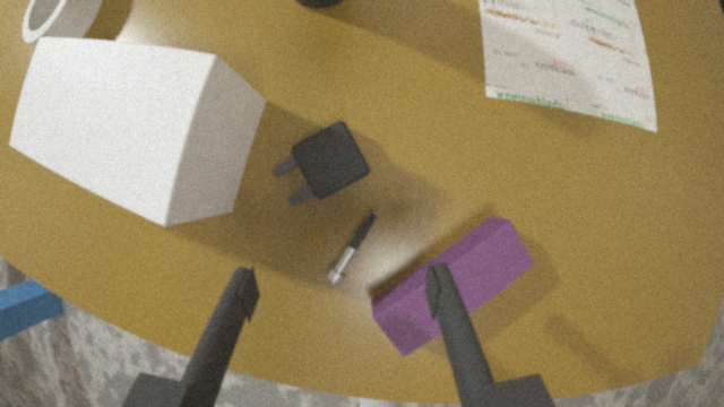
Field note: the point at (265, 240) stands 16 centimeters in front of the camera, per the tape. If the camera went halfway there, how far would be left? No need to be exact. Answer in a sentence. It works out to 8 centimeters.
